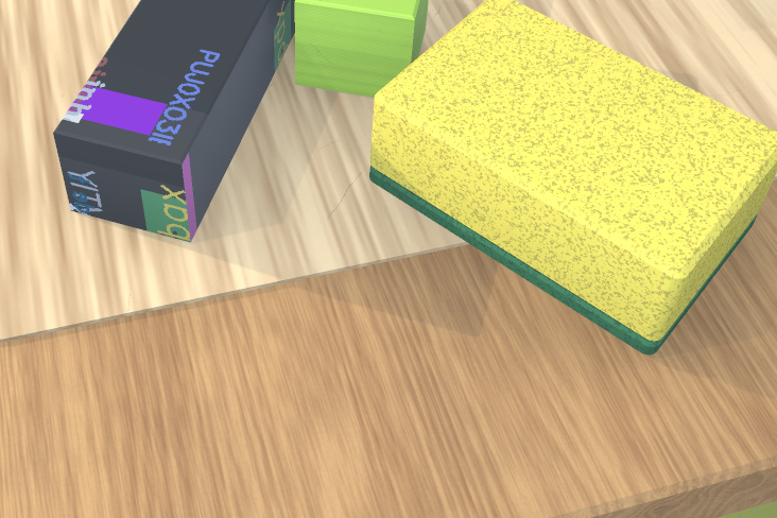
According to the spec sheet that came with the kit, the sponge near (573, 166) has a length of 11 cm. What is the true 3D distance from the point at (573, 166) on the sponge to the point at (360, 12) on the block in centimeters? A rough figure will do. 9 cm
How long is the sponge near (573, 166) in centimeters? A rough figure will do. 11 cm
